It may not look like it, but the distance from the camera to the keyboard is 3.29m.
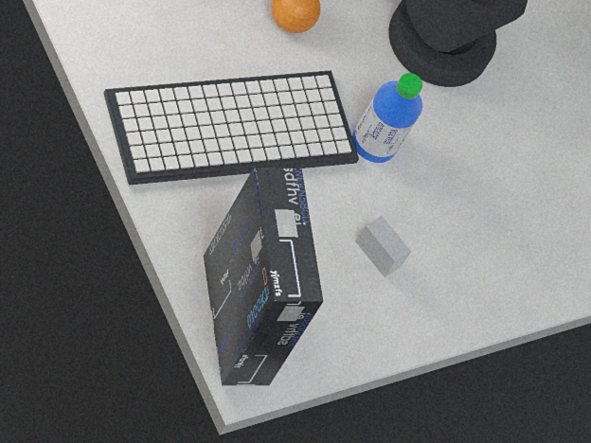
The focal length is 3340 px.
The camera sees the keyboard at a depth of 3.29m.
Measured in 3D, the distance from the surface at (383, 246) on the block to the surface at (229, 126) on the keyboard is 0.19m.
